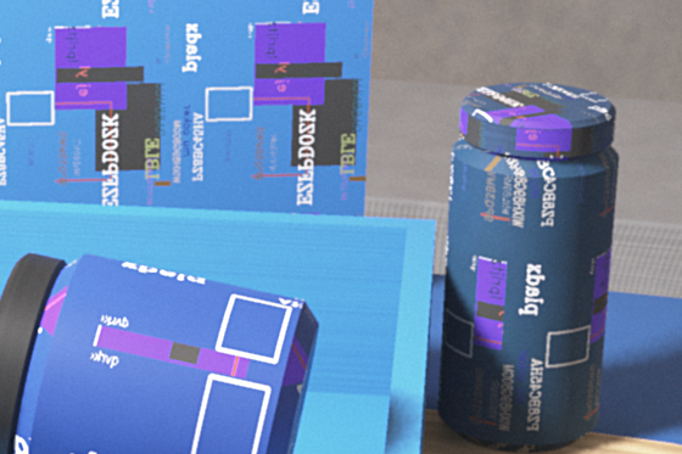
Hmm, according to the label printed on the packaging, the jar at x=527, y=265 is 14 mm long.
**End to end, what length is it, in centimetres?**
That 14 mm doesn't fit this picture. I'd estimate 14.1 centimeters.

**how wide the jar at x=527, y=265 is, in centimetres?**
6.1 centimeters.

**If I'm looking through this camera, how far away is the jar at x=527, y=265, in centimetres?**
95 centimeters.

